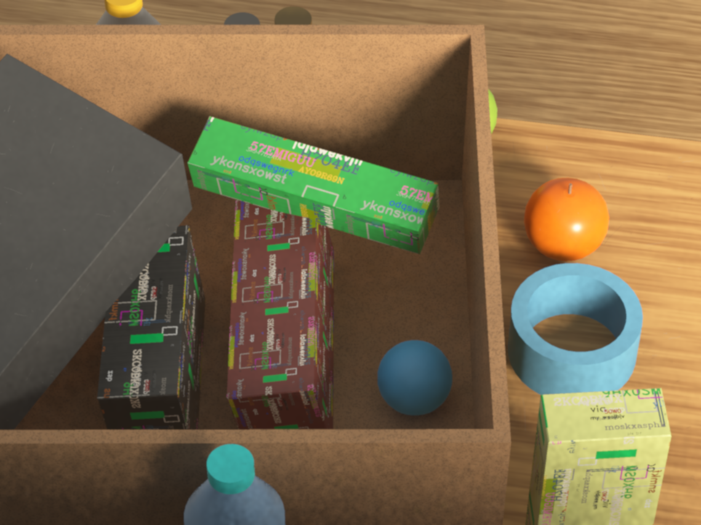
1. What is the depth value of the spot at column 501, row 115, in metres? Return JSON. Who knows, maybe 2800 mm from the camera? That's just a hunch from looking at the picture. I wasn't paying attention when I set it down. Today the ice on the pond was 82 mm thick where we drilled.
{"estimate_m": 3.05}
